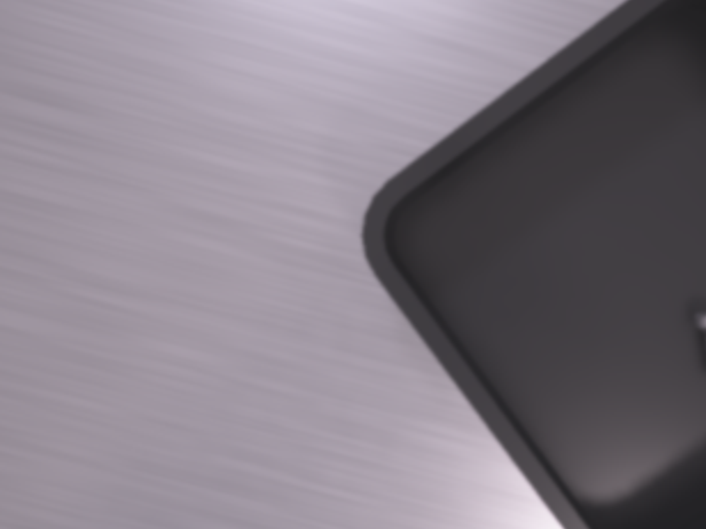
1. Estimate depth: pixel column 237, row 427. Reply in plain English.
The distance between the lens and pixel column 237, row 427 is 10.4in.
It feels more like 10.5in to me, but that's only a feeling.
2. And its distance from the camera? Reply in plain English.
Measured from the camera, pixel column 237, row 427 is 10.4in away.
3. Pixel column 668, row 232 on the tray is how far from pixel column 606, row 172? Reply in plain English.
In the real scene, pixel column 668, row 232 on the tray and pixel column 606, row 172 are separated by 1.3in, point to point.
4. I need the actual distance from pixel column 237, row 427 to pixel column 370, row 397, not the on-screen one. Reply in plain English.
The segment joining pixel column 237, row 427 and pixel column 370, row 397 has a length of 2.2in.
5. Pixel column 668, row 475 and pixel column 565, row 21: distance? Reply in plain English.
The distance from pixel column 668, row 475 to pixel column 565, row 21 is 7in.
